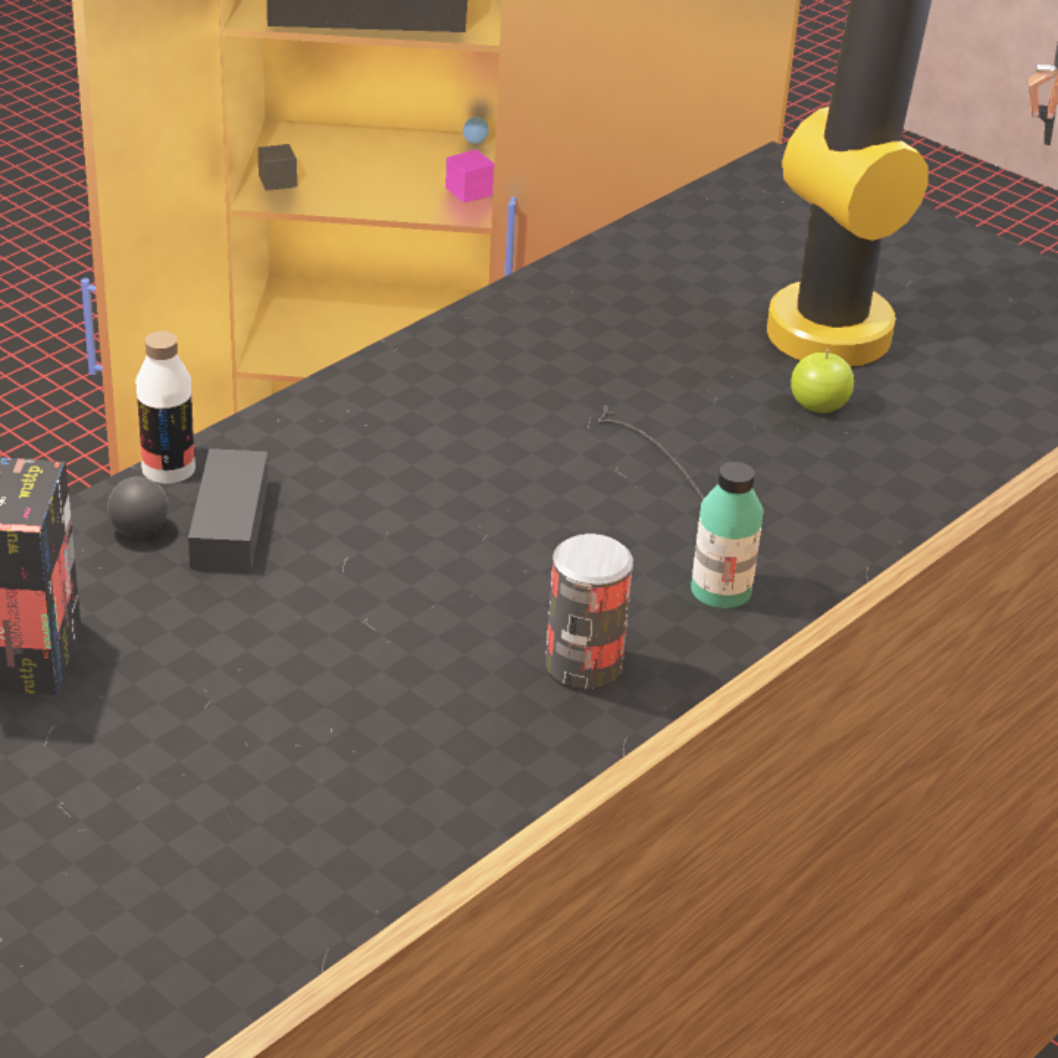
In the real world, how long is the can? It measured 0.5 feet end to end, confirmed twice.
0.5 feet.
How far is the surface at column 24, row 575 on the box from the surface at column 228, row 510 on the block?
1 foot.
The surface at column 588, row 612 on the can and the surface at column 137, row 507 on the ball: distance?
1.7 feet.
